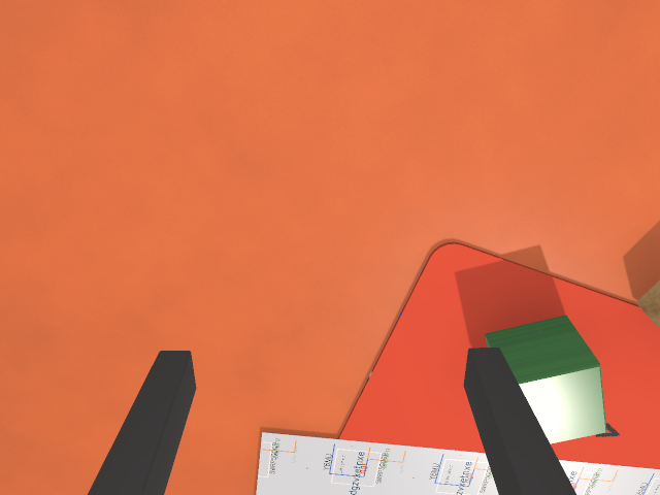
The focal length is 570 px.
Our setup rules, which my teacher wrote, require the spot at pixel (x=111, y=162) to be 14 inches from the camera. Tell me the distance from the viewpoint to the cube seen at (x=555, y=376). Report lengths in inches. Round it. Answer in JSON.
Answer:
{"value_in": 9}
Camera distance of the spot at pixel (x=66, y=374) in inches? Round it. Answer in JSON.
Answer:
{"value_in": 12}
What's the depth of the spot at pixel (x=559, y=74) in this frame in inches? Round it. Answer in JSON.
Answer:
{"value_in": 9}
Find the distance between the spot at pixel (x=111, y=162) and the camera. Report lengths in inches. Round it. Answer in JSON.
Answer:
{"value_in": 10}
